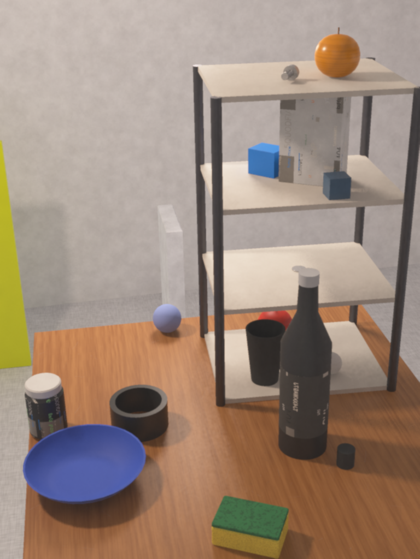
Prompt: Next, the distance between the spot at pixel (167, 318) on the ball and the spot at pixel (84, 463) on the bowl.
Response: approx. 410 mm

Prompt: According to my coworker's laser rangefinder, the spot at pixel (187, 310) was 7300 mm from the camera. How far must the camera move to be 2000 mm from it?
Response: 5300 mm

